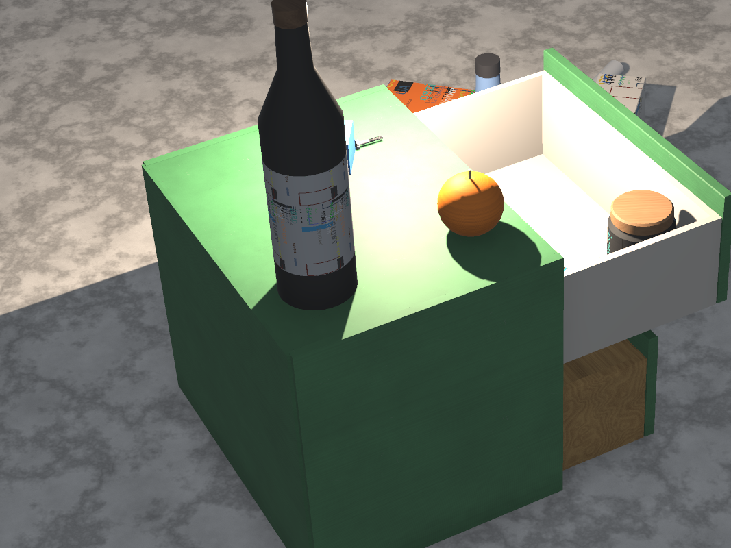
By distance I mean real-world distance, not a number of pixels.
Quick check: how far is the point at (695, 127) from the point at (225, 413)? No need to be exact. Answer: Between the point at (695, 127) and the point at (225, 413), the distance is 0.9 m.
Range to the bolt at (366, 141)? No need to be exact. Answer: In camera coordinates, the bolt at (366, 141) has a depth of 1.9 m.
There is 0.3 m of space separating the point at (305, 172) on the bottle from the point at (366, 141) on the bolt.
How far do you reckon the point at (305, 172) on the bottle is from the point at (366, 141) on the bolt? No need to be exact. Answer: From the point at (305, 172) on the bottle to the point at (366, 141) on the bolt it is 0.3 m.
